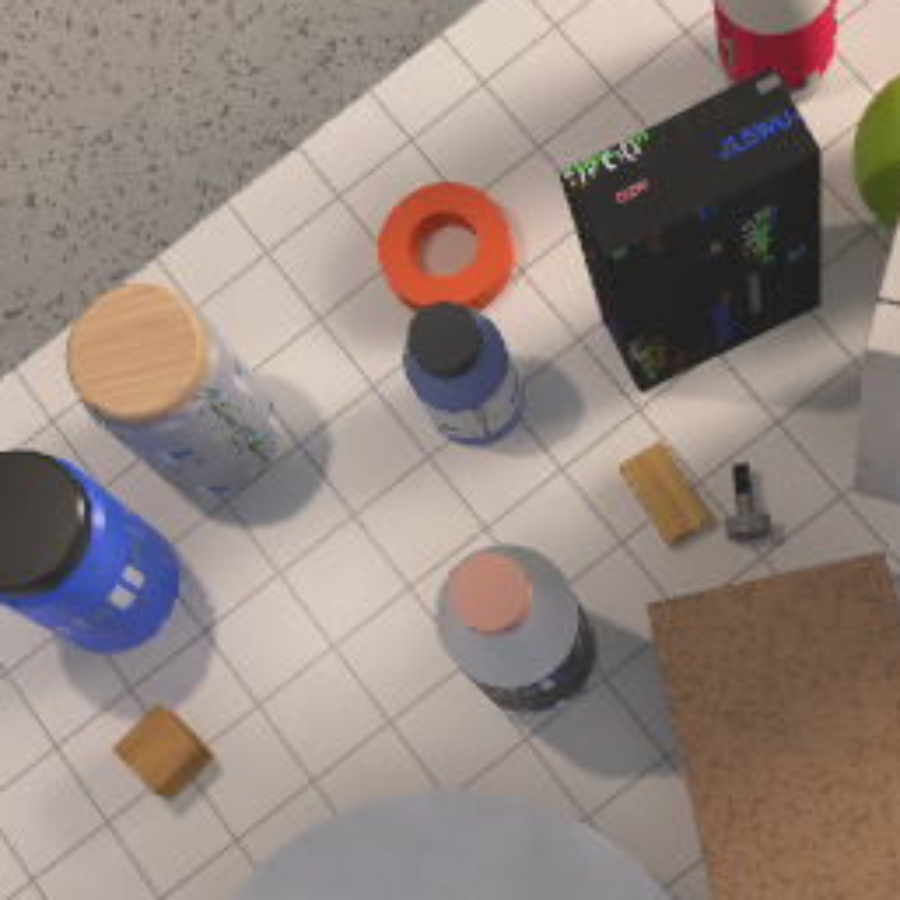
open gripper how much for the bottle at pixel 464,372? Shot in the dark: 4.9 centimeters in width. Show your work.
Depth ≈ 92.0 cm
Edge pixels: (419, 395), (507, 351)
Apparent size = √((507 − 419)² + (395 − 351)²) = 98 px
Focal length ≈ 2170 px
Actual size = depth × apparent size ÷ focal length = 92.0 × 98 ÷ 2170 = 4.2 cm
